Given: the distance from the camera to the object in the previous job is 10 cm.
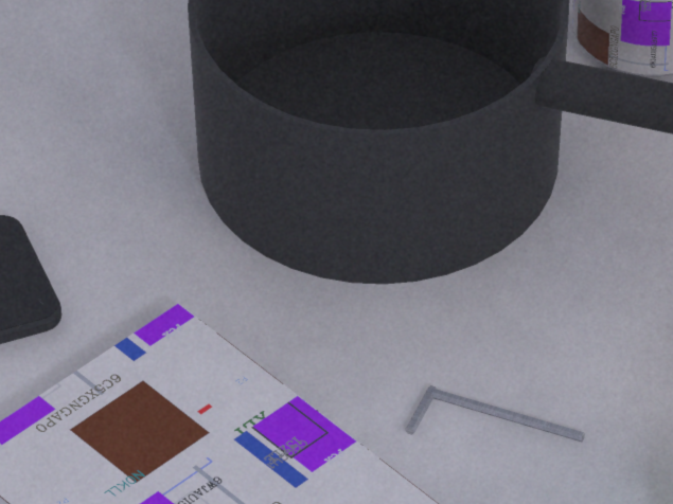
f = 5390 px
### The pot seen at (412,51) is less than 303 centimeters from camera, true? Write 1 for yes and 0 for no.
1

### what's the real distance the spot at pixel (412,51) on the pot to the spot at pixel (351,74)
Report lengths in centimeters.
3 centimeters

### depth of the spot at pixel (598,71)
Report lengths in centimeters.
236 centimeters

